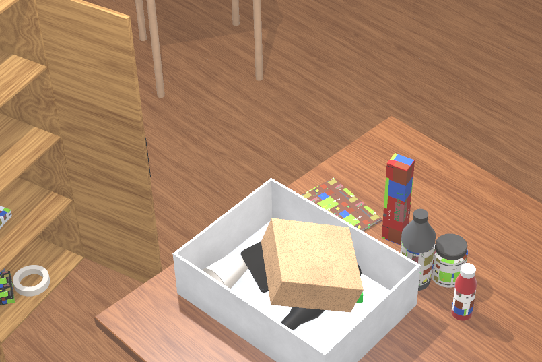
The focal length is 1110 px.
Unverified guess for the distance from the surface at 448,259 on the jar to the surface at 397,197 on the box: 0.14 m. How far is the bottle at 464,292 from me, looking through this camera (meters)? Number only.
2.2
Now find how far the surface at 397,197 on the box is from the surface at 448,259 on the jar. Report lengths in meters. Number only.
0.17
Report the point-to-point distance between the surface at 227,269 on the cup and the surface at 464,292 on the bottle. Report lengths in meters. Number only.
0.48
